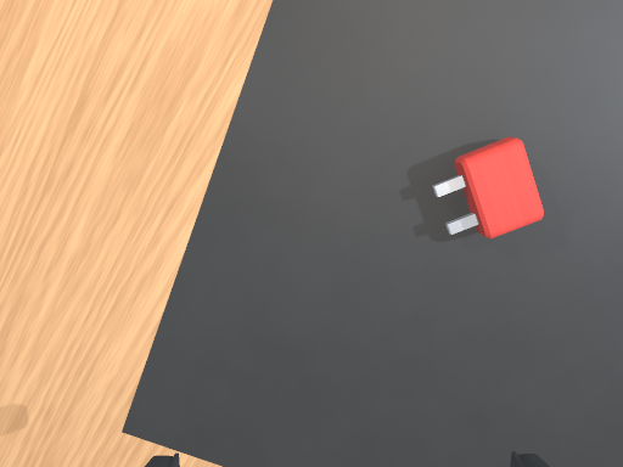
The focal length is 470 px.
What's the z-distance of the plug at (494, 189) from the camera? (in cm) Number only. 24.1
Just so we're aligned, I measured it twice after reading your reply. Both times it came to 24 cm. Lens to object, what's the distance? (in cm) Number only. 24
